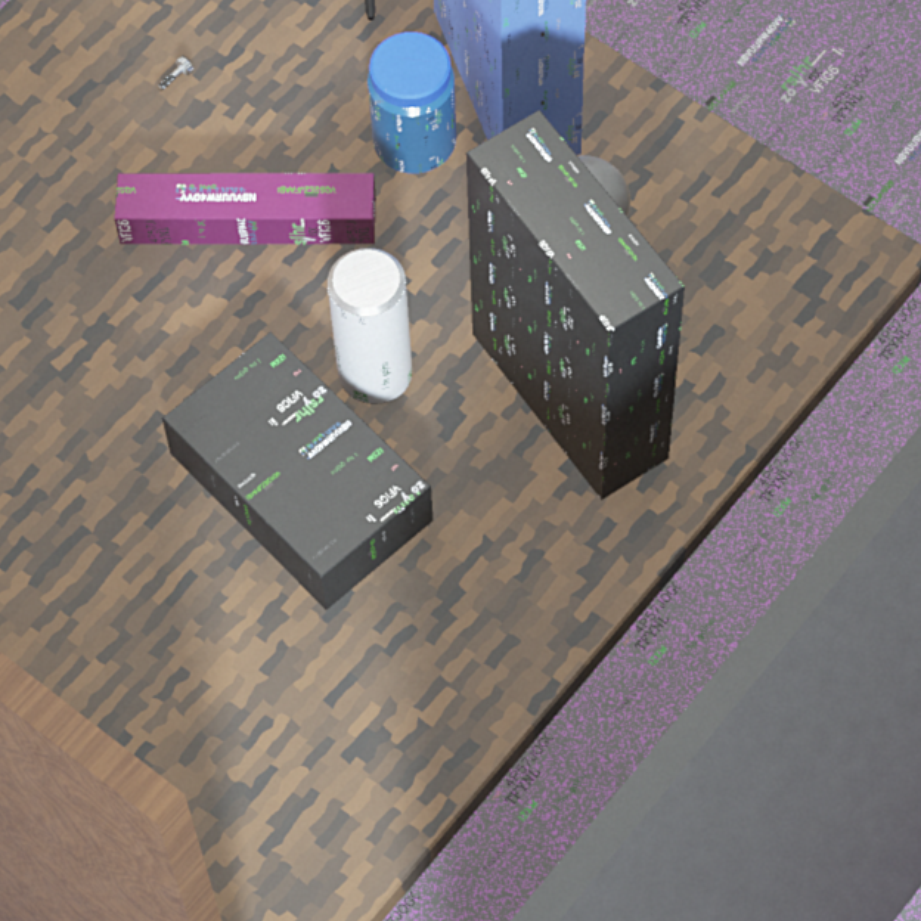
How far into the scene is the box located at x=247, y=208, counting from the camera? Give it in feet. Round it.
7

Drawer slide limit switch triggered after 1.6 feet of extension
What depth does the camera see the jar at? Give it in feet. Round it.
7

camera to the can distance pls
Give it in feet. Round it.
7

